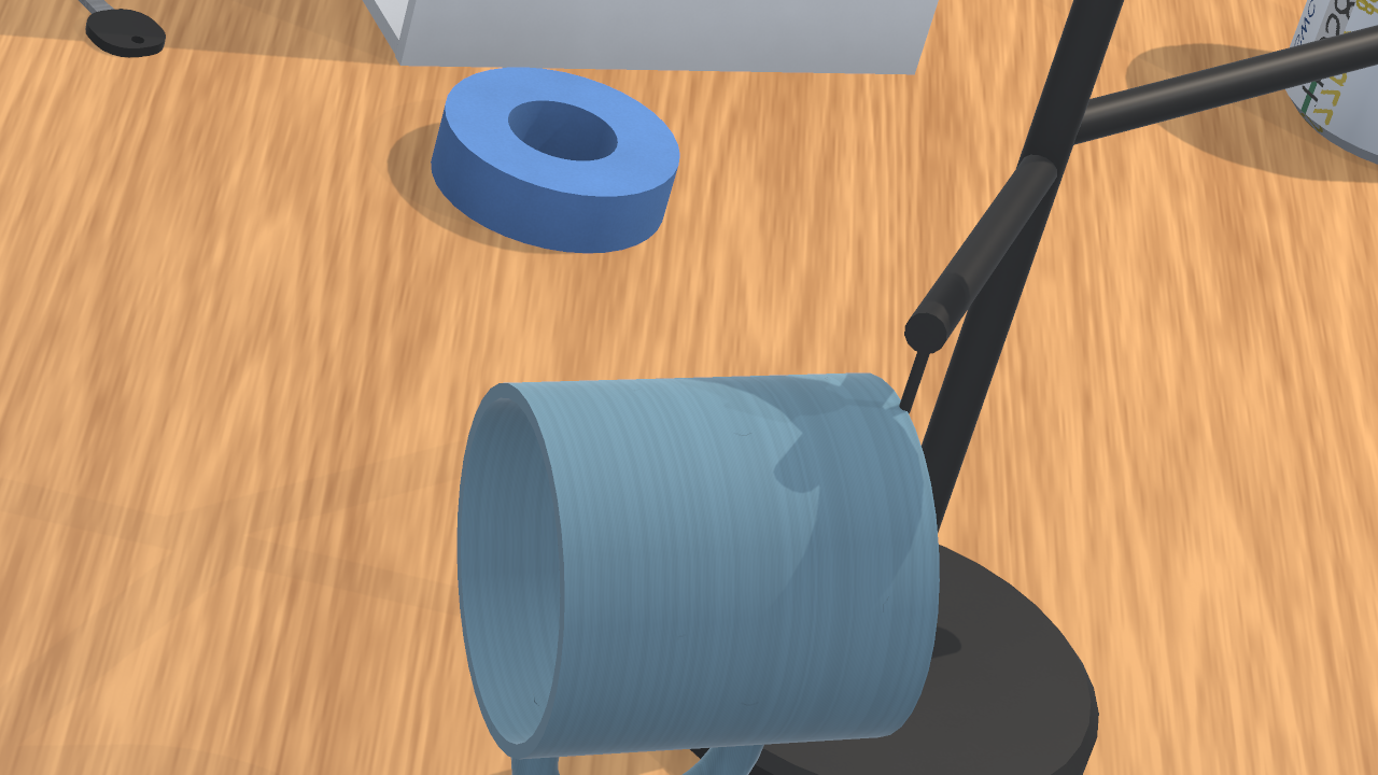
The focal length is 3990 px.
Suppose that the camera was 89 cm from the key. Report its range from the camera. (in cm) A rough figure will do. 89 cm
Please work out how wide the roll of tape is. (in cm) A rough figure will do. 5 cm
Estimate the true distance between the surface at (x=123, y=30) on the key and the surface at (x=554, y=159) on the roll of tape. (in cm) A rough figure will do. 10 cm
